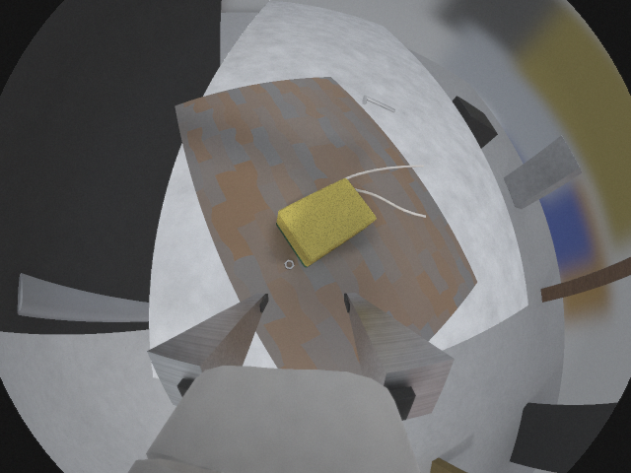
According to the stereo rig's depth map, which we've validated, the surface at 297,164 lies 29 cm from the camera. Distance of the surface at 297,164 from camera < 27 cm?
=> no
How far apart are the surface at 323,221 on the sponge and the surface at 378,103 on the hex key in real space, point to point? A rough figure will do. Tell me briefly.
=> Straight line: 35 cm.
